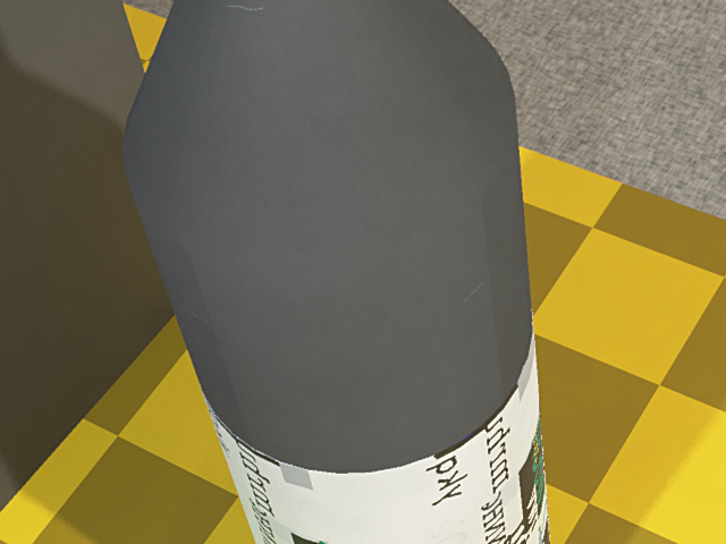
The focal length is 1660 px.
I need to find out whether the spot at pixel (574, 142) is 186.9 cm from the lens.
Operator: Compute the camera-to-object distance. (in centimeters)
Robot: 179.6
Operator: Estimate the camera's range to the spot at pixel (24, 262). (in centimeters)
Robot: 54.8
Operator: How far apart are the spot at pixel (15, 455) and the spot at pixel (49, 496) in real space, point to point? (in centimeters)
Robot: 2
